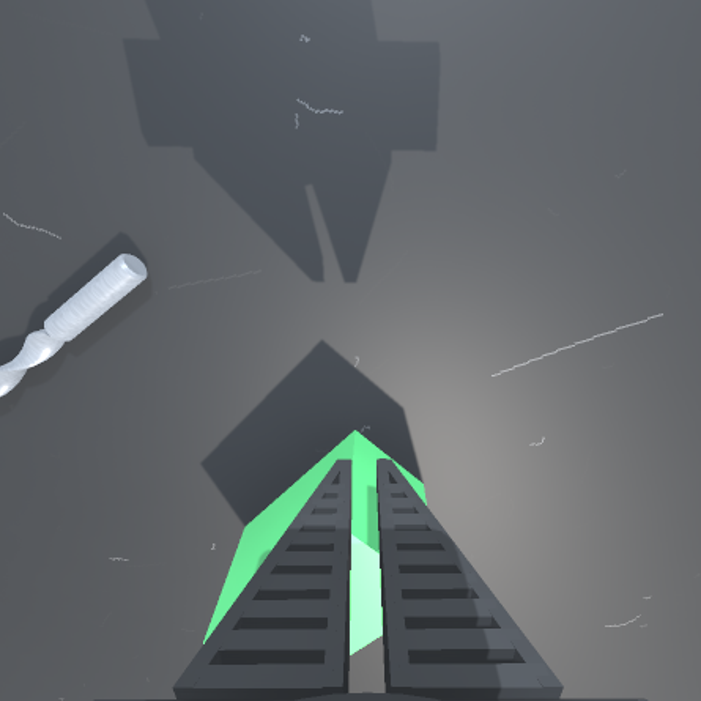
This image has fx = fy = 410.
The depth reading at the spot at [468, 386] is 18.3 cm.
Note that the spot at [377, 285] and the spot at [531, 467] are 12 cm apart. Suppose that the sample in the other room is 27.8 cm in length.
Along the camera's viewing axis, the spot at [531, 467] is 20.3 cm out.
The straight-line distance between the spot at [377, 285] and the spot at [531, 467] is 12 cm.
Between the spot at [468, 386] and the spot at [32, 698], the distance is 39.2 cm.
